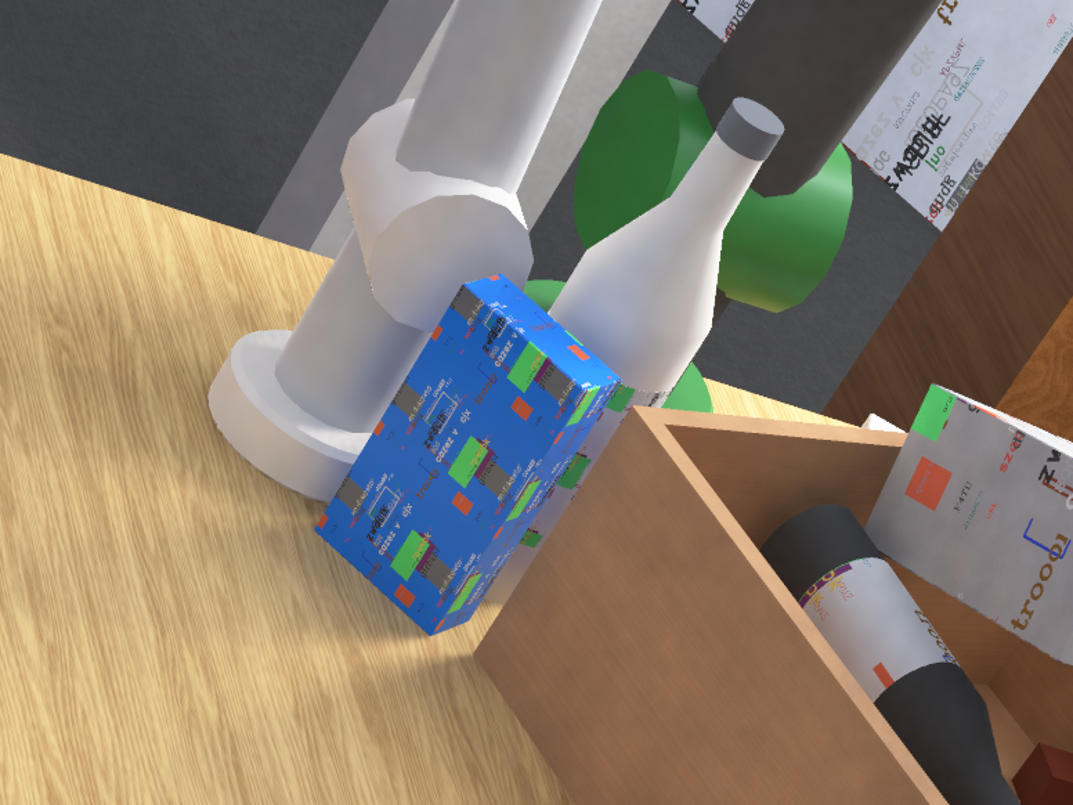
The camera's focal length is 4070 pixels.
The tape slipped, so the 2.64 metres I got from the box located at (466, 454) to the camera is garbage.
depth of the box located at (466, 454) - 2.06 metres
